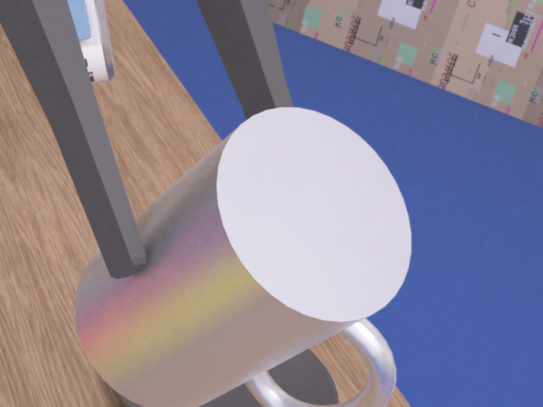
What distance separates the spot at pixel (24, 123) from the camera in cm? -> Estimated at 117.2 centimetres.
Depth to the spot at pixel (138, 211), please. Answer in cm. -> Its depth is about 108 centimetres.
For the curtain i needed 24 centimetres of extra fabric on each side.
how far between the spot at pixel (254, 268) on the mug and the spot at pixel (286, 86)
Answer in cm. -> About 12 centimetres, straight-line.
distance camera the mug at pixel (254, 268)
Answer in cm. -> It's roughly 34.4 centimetres from the lens.
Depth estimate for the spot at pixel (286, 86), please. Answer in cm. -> Close to 44.5 centimetres.
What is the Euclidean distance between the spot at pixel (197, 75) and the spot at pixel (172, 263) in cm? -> That's roughly 297.2 centimetres.
